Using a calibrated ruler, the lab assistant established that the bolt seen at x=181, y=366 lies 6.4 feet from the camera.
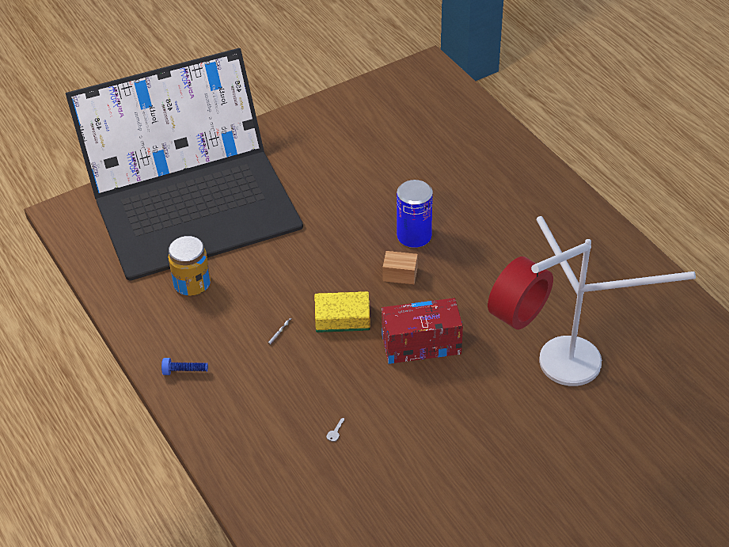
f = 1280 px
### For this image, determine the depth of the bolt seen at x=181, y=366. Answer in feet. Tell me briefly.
6.4 feet, as you mentioned.

